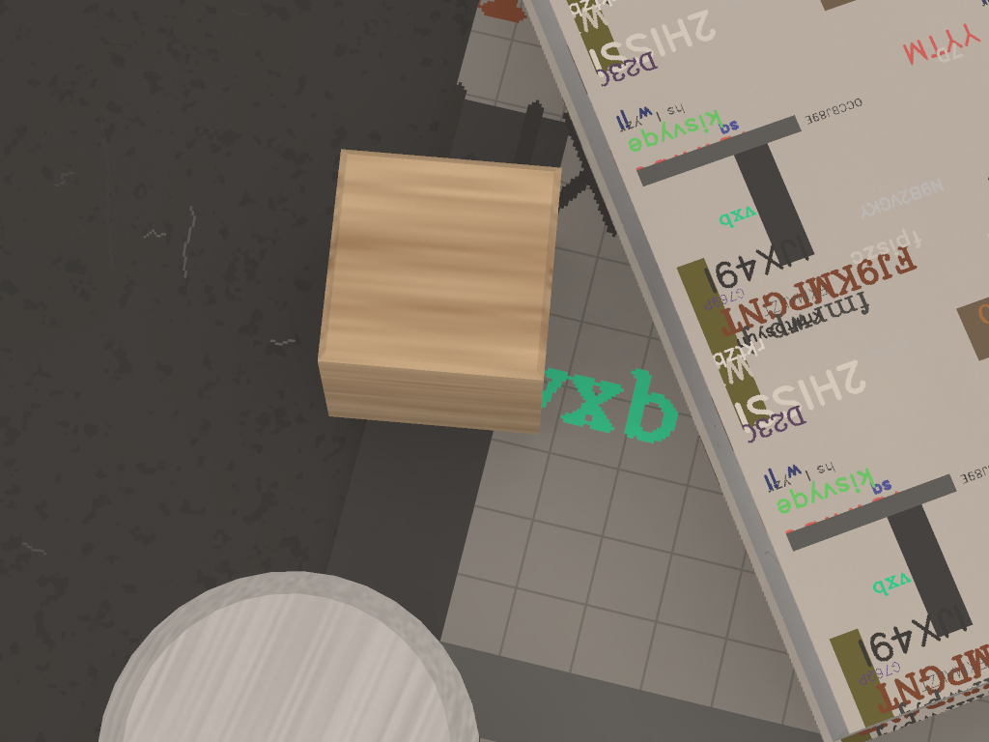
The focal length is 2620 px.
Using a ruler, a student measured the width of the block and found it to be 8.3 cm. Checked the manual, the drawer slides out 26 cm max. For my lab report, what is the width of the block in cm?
8.3 cm
